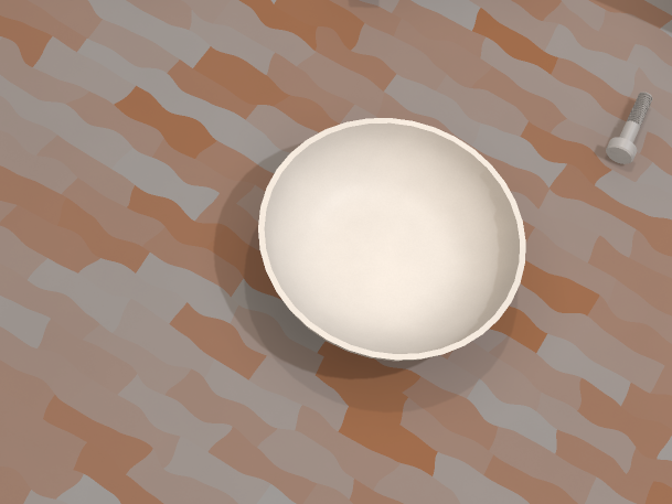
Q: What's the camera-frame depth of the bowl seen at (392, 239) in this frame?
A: 97 cm
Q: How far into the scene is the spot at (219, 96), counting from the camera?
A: 100 cm
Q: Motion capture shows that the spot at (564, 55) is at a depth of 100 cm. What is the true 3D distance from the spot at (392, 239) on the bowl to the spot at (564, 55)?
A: 15 cm
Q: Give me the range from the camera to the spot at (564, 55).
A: 100 cm
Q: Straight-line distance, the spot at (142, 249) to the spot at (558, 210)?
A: 21 cm
